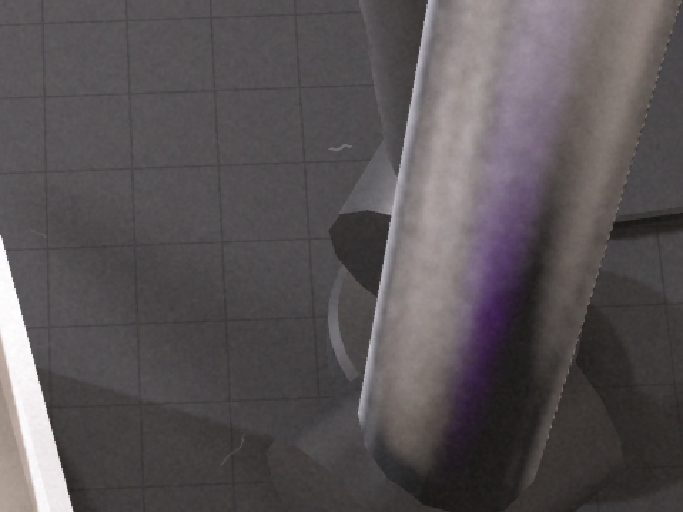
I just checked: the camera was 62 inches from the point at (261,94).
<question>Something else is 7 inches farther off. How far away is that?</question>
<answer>69 inches.</answer>
